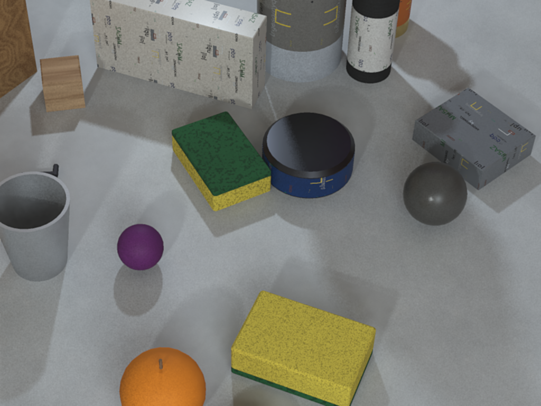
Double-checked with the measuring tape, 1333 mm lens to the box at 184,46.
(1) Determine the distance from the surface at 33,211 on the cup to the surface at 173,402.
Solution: It comes to 285 mm.
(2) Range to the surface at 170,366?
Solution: 1036 mm from the camera.
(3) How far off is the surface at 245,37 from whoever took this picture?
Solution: It's 1290 mm away.
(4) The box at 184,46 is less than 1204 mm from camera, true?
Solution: Nope.
